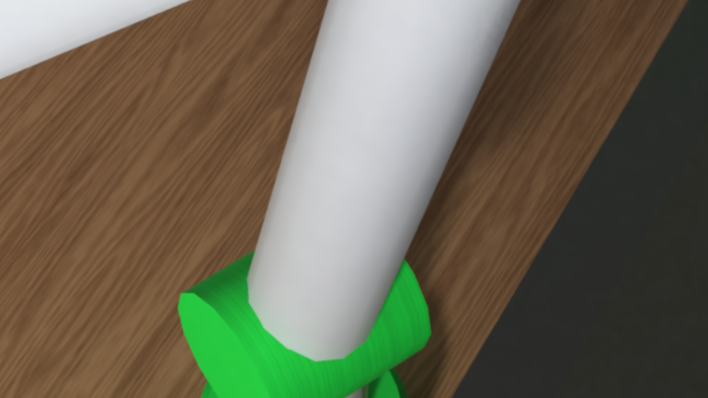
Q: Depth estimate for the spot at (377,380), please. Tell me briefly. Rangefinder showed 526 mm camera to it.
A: From what you told me, 526 mm.
